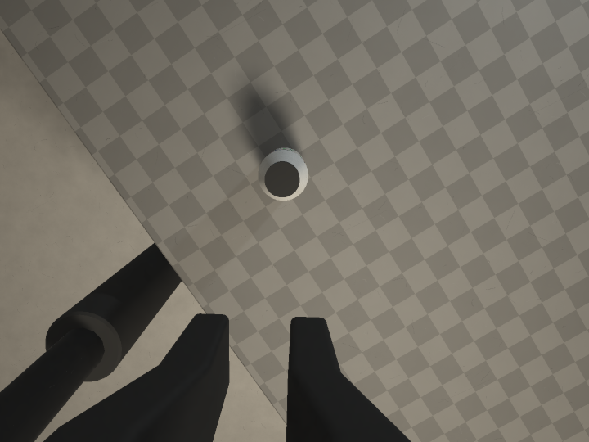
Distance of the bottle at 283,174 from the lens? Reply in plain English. About 370 mm.
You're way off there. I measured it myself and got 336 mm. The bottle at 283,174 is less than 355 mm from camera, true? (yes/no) yes
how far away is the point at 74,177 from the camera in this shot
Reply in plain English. 1238 mm from the camera.
